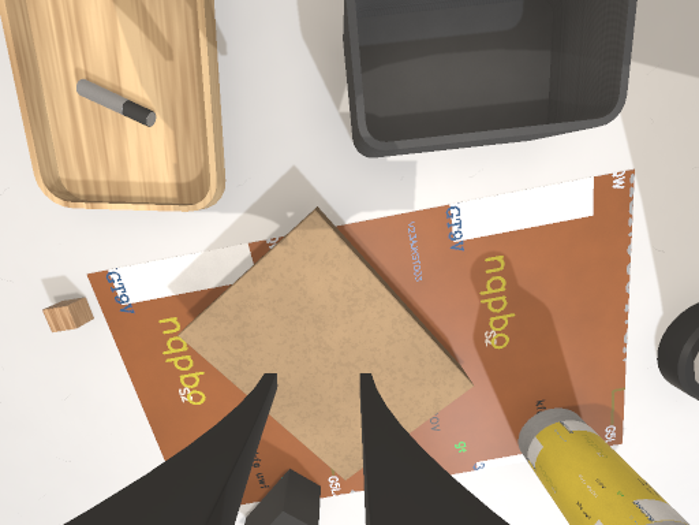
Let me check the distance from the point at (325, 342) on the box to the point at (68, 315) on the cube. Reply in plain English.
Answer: It's about 0.185 m.
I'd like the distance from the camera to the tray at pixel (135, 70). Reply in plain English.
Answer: I'd estimate 0.203 m.
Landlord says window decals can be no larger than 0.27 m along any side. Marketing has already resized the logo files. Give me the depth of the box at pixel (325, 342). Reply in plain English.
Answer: It's roughly 0.228 m from the lens.
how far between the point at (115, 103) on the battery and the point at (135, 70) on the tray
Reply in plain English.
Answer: About 0.026 m apart.
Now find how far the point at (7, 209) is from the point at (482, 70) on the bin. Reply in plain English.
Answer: Around 0.344 m, point to point.
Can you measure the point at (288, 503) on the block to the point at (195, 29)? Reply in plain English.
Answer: Approximately 0.354 m.
